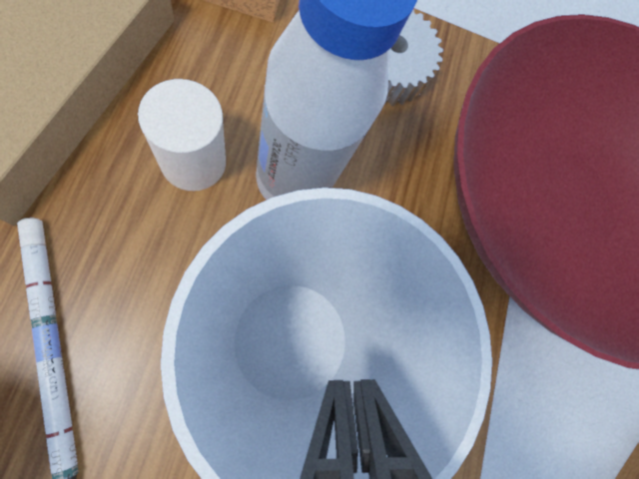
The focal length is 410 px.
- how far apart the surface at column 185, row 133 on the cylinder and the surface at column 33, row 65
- roughly 8.4cm
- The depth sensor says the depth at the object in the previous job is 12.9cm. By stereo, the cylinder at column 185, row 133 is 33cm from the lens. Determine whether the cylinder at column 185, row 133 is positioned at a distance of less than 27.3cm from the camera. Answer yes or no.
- no
